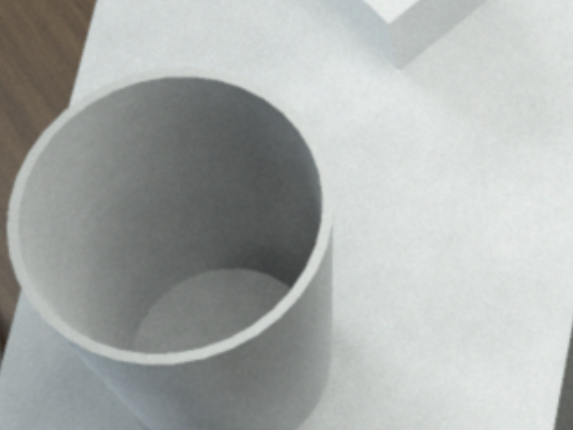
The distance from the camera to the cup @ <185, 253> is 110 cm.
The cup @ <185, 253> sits 110 cm from the camera.
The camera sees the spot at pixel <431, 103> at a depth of 113 cm.
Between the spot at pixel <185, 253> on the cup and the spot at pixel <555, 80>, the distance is 15 cm.
